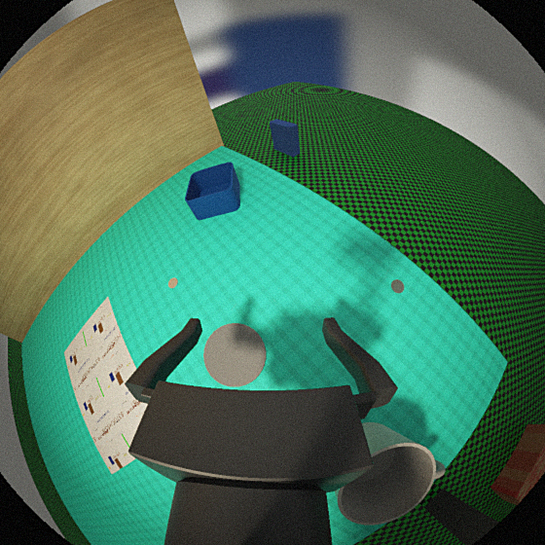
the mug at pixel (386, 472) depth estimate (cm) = 14
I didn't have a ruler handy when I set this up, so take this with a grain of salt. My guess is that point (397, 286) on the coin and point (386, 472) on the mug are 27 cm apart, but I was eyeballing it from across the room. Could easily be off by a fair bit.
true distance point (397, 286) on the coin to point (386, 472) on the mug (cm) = 26
